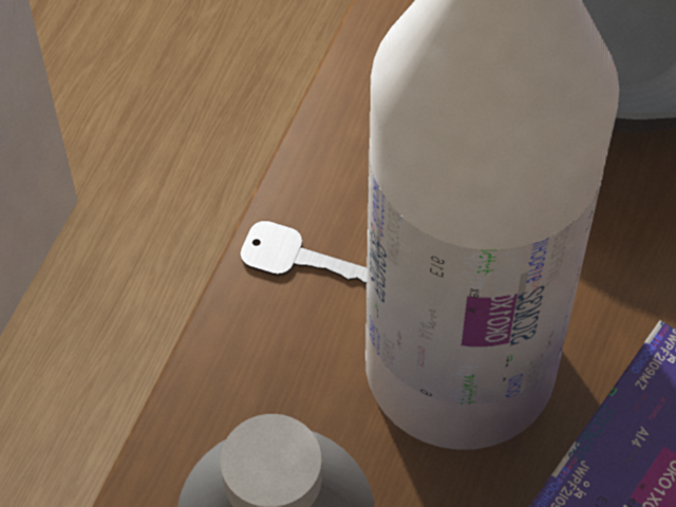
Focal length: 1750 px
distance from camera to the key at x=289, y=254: 717 mm
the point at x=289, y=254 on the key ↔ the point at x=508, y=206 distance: 205 mm
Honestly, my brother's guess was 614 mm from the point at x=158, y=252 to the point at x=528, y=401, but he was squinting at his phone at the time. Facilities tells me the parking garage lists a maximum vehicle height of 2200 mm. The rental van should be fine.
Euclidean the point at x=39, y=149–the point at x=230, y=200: 199 mm
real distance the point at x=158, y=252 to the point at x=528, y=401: 920 mm
